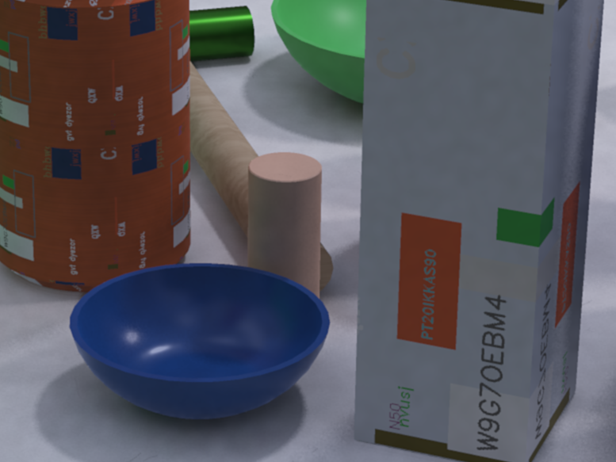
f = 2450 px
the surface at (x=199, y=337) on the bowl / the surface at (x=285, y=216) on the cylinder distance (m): 0.06
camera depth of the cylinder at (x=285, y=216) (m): 0.982
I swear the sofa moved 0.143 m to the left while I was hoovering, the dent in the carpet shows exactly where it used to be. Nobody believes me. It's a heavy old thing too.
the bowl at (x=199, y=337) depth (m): 0.99
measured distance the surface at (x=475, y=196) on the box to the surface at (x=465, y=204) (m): 0.005
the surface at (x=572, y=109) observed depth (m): 0.881
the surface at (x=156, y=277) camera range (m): 0.991
